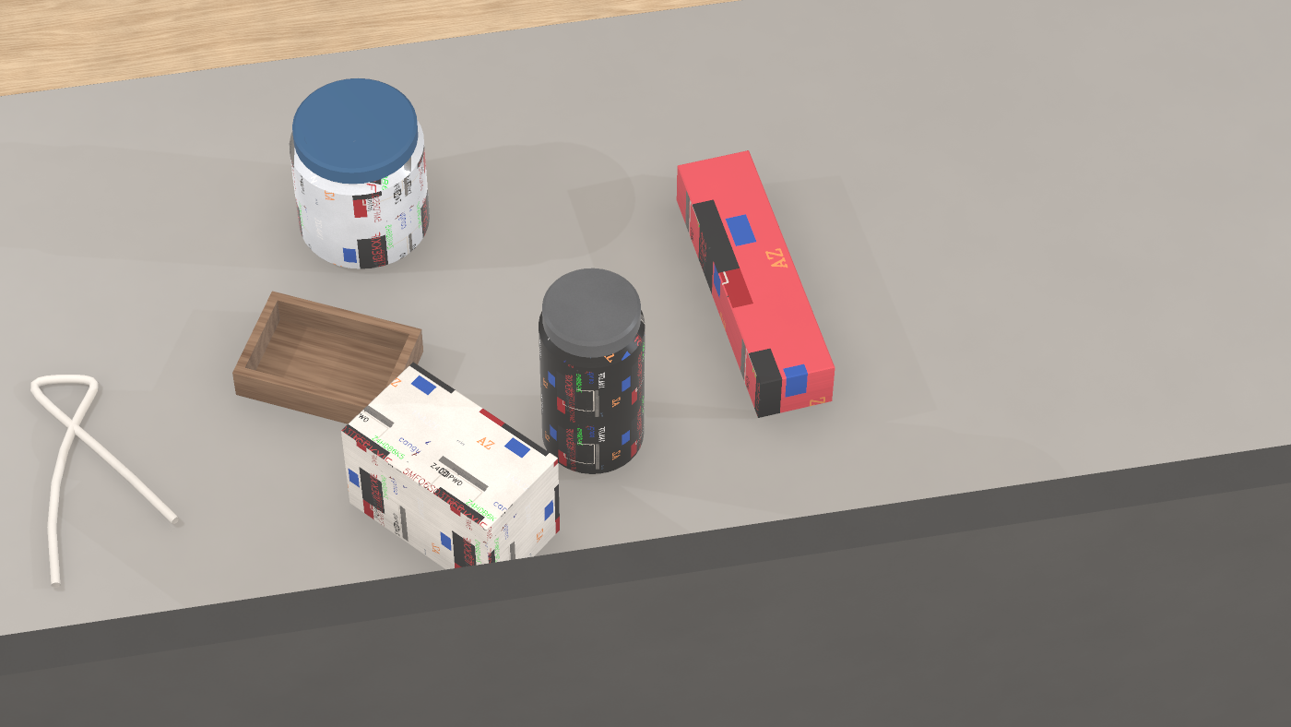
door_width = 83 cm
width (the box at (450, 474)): 10 cm
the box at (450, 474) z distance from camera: 190 cm
